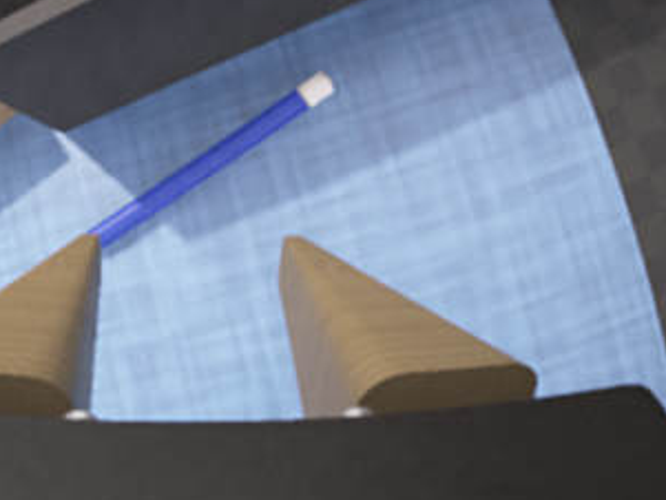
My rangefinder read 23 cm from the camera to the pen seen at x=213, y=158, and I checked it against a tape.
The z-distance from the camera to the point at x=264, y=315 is 23.4 cm.
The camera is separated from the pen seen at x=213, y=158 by 23 cm.
